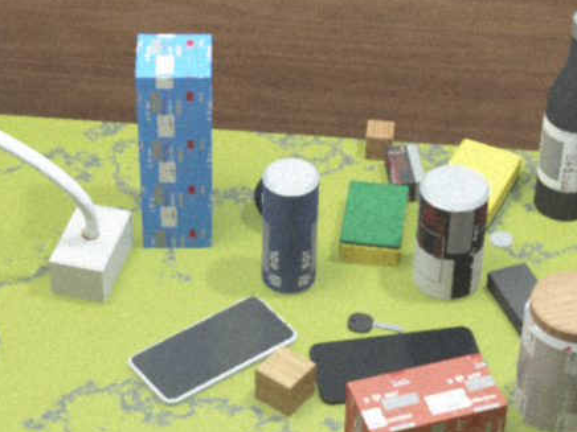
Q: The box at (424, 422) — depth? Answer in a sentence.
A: The depth is 1.61 meters.
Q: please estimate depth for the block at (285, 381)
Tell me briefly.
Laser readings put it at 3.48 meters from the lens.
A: 3.48 meters, as you mentioned.
